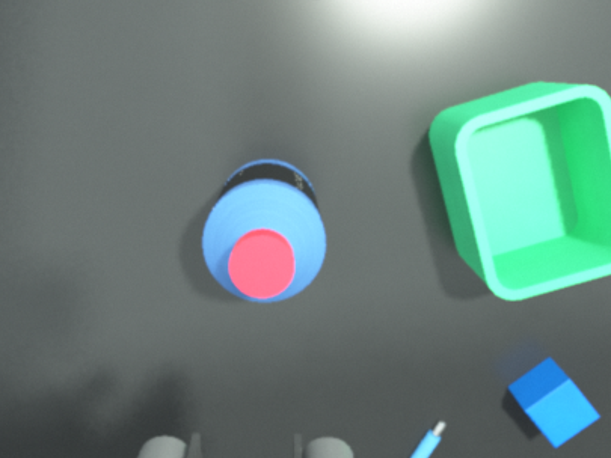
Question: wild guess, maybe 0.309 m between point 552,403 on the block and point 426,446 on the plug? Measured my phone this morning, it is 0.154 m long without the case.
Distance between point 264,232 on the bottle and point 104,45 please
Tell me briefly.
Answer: Looks like 0.182 m.

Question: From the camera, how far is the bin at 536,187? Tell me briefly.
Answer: 0.432 m or so.

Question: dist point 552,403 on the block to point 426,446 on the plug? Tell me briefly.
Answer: Somewhere around 0.092 m.

